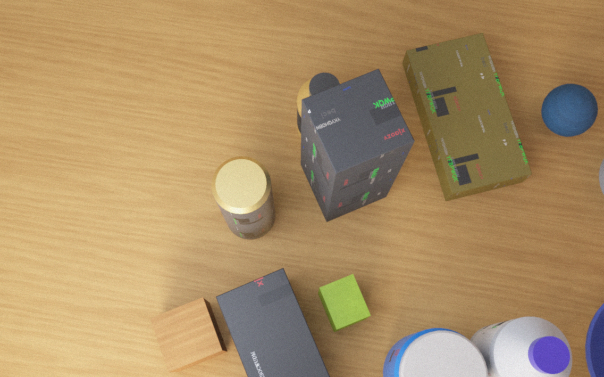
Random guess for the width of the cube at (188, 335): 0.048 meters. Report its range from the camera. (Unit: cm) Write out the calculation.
Physical span: about 5.8 cm
Edge pixels: (159, 345), (217, 324)
Span in the image = sqrt((217 - 159)^2 + (345 - 324)^2) = 62 px
Focal length: about 700 px
Distance from the camera = focal length * physical span / span in the image = 700 * 5.8 / 62 = 65.5 cm
